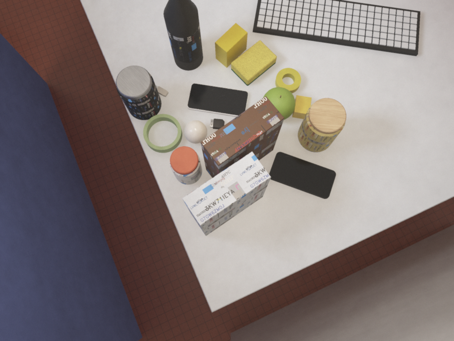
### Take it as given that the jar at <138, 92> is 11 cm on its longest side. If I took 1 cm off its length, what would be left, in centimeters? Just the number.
10

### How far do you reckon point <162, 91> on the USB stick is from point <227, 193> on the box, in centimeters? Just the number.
32

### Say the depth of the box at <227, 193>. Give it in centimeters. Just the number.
62.6

